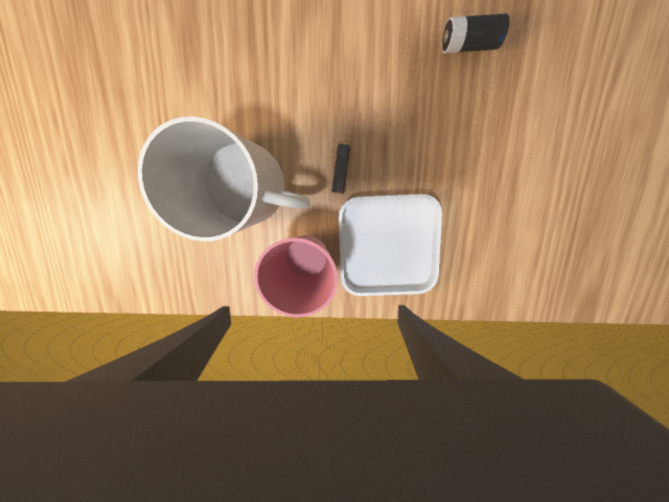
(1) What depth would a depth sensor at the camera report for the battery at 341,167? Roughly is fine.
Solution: About 0.27m.
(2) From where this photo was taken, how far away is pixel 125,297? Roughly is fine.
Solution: About 0.32m.
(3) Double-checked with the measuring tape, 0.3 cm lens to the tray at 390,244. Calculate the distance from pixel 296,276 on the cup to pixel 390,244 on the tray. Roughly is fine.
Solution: About 0.12m.
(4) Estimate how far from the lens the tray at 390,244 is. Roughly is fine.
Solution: That 0.3 cm doesn't fit this picture. I'd estimate 0.3m.
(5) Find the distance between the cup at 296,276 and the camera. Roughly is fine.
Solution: About 0.3m.
